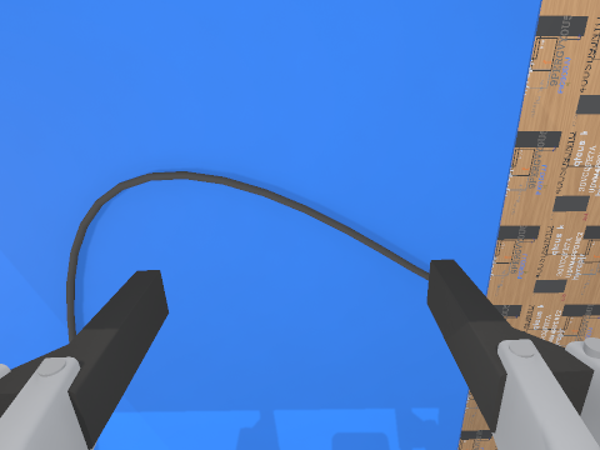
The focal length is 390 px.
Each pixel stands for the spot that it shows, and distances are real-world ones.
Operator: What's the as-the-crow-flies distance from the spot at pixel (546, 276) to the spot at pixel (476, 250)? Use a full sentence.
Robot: Measured in 3D, the distance from the spot at pixel (546, 276) to the spot at pixel (476, 250) is 105.1 cm.
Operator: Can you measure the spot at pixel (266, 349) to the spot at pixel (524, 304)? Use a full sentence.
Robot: The spot at pixel (266, 349) and the spot at pixel (524, 304) are 110.9 cm apart.
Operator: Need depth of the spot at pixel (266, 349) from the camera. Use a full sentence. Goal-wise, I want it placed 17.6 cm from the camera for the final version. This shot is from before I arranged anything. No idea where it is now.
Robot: The camera is separated from the spot at pixel (266, 349) by 27.7 cm.
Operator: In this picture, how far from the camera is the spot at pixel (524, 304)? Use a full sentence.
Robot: The distance from the camera to the spot at pixel (524, 304) is 113.4 cm.
